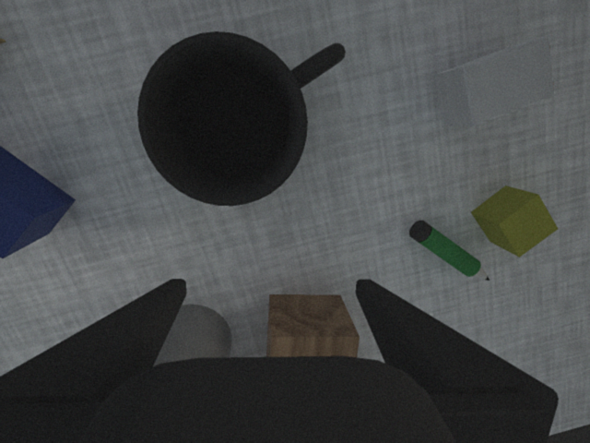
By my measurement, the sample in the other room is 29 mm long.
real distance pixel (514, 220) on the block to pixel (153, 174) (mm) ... 267
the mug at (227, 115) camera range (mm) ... 238
